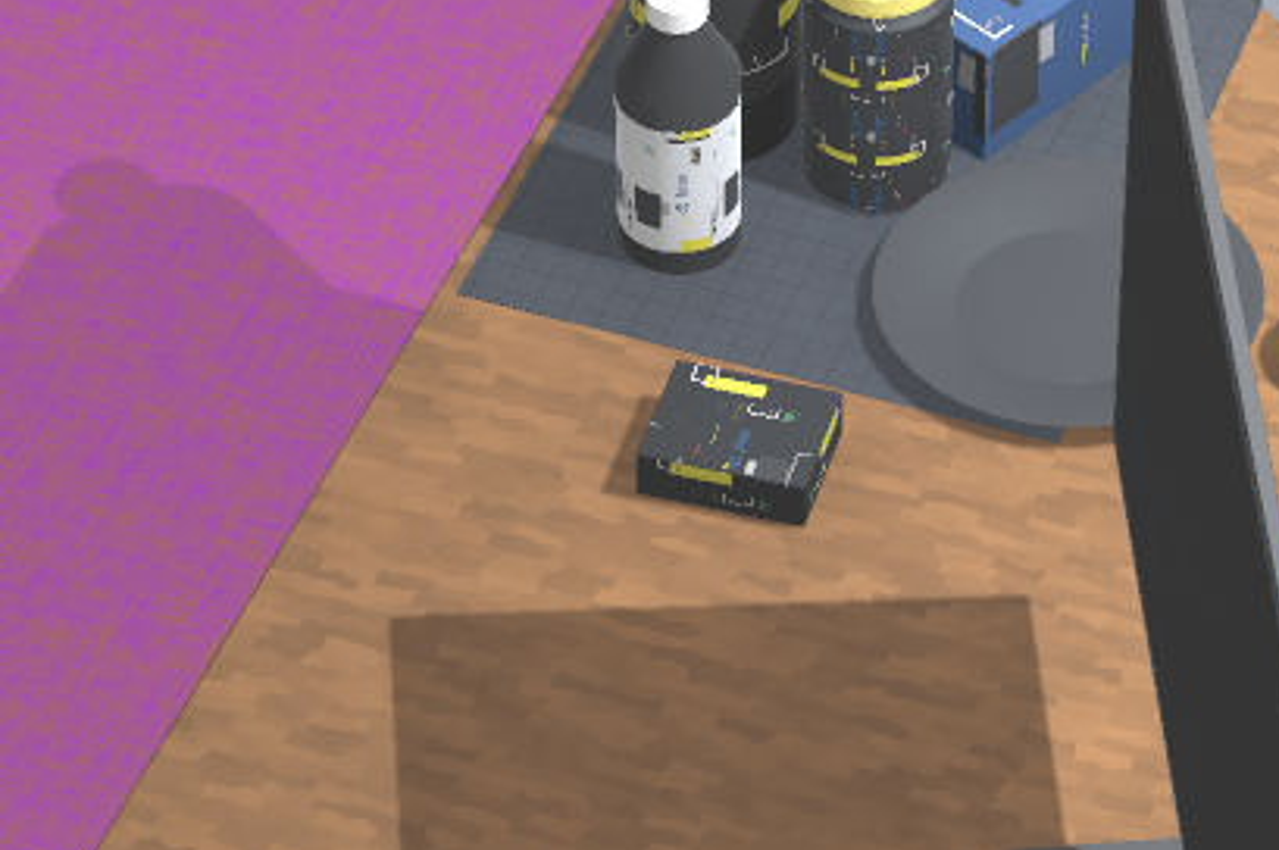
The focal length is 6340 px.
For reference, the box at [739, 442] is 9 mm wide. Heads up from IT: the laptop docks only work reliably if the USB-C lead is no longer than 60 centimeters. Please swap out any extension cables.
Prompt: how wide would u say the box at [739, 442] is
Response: It looks closer to 9 centimeters, so I'd double-check that 9 mm.

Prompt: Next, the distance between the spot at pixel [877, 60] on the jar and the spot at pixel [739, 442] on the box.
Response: 21 centimeters

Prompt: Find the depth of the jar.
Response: 312 centimeters

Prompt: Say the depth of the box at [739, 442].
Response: 303 centimeters

